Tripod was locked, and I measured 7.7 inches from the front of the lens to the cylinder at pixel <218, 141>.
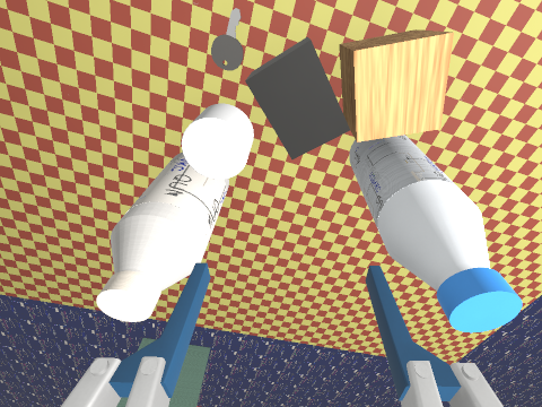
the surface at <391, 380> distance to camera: 79.5 inches
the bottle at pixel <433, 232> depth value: 4.8 inches
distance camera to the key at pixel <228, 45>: 7.6 inches
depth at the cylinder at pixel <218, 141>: 7.7 inches
